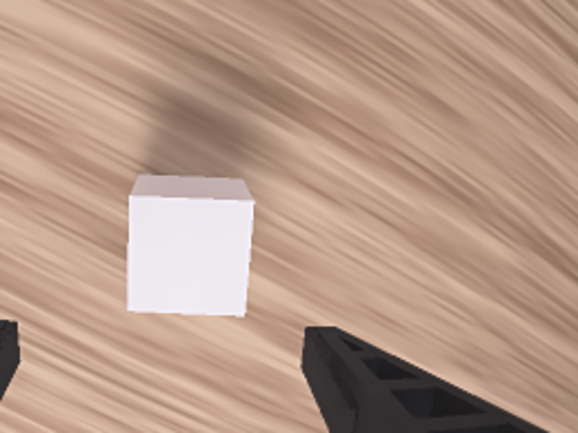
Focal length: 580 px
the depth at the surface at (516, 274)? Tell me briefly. Close to 24.9cm.
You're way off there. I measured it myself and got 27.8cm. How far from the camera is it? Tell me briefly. From what you told me, 27.8cm.
